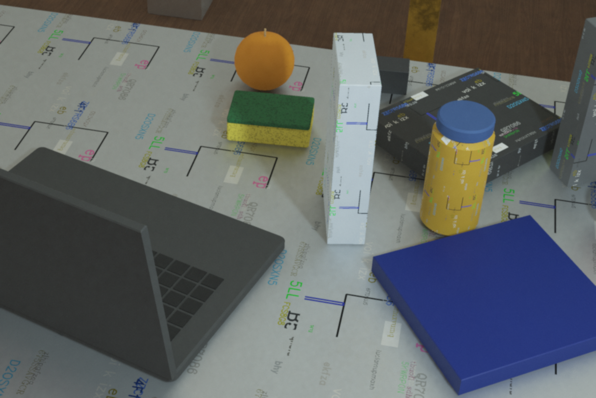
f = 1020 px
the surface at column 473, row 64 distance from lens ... 3.026 m
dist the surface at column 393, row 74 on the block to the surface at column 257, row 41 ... 0.171 m
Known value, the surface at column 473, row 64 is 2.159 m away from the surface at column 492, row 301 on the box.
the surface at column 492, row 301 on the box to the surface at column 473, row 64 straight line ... 2.159 m
